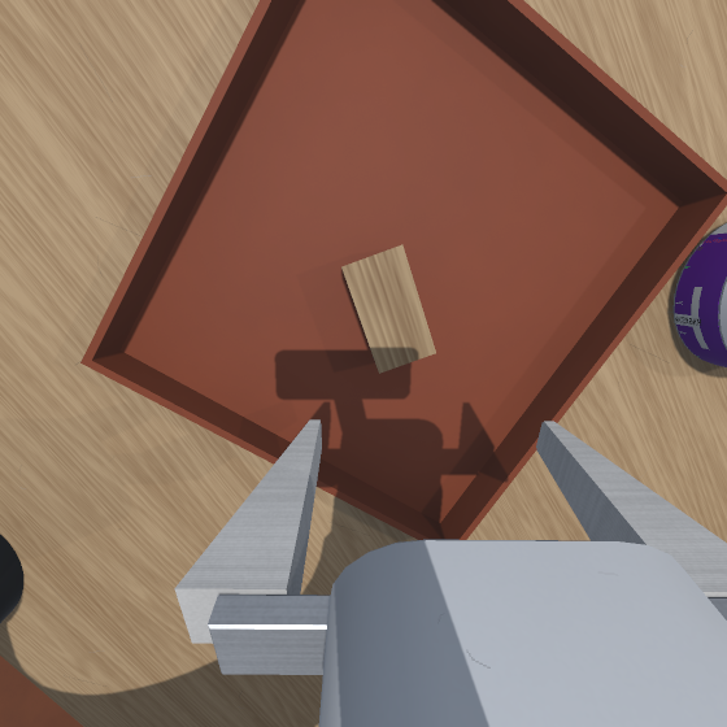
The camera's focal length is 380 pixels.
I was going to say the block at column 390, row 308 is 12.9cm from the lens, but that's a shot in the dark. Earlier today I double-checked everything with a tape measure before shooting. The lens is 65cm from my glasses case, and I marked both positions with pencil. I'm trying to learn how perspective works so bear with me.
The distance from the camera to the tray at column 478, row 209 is 19.4cm.
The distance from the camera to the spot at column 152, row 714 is 26.4cm.
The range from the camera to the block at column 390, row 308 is 18.1cm.
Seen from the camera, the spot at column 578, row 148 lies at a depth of 19cm.
